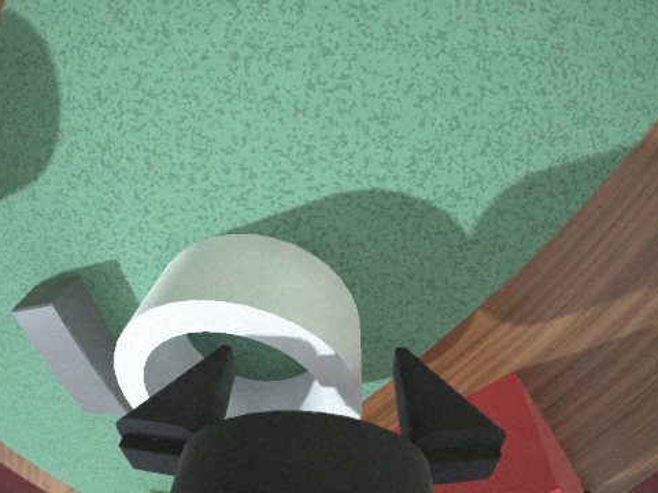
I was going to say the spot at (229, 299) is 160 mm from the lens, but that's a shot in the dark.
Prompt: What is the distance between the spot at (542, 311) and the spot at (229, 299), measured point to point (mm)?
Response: 150

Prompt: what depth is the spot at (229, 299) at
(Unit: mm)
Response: 127

